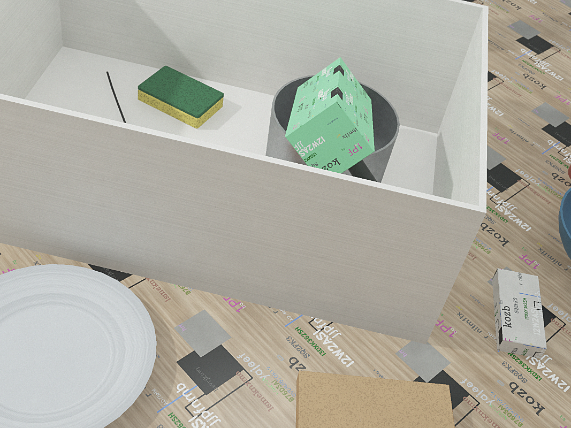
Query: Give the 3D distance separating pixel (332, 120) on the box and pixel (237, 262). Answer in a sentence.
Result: Between pixel (332, 120) on the box and pixel (237, 262), the distance is 19 cm.
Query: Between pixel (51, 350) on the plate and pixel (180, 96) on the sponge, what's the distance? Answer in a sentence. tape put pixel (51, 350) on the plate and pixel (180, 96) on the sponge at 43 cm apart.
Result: The distance from pixel (51, 350) on the plate to pixel (180, 96) on the sponge is 43 cm.
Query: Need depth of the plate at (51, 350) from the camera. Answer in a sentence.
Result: The plate at (51, 350) has a depth from the camera of 83 cm.
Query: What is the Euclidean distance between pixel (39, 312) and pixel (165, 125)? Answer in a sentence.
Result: The straight-line distance between pixel (39, 312) and pixel (165, 125) is 35 cm.
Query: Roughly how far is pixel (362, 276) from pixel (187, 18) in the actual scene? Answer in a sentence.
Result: The direct distance between pixel (362, 276) and pixel (187, 18) works out to 49 cm.
